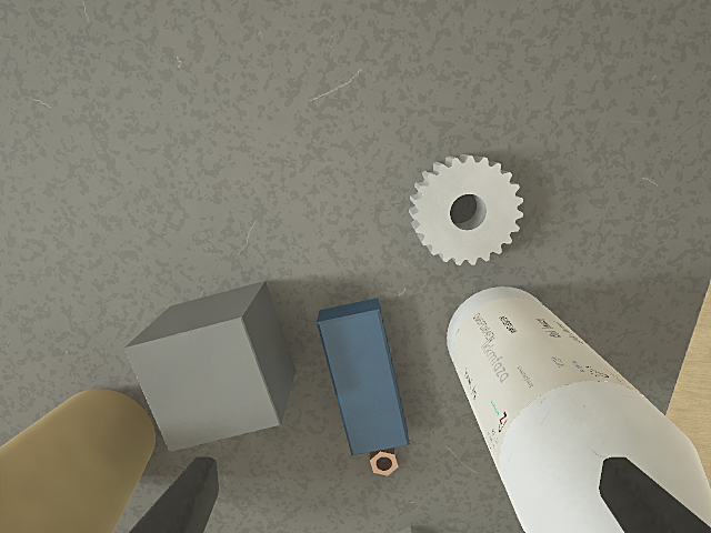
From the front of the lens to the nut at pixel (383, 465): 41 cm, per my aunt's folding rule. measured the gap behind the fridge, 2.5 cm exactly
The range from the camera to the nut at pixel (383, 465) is 41 cm.
